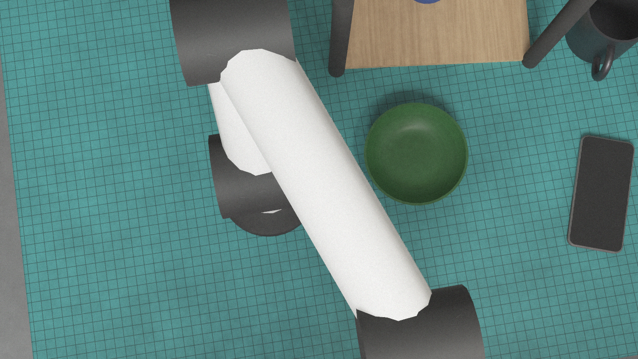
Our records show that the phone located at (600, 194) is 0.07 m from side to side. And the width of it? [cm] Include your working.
Actual size ≈ 7.0 cm (as stated)
Answer: 7.0 cm
